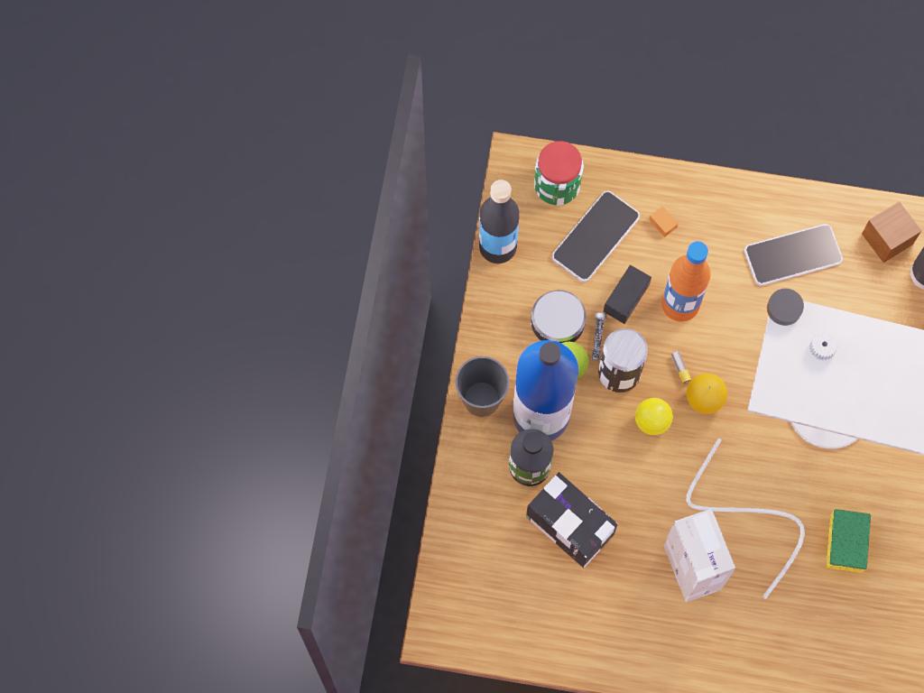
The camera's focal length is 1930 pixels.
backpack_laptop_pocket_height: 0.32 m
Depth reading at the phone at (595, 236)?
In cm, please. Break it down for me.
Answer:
Physical size ≈ 14.6 cm
Endpoints: (567, 270), (624, 202)
Apparent size = √((624 - 567)² + (270 - 202)²) = 89 px
Distance from the camera = focal length · physical size / apparent size = 1930 · 14.6 / 89 = 316.6 cm
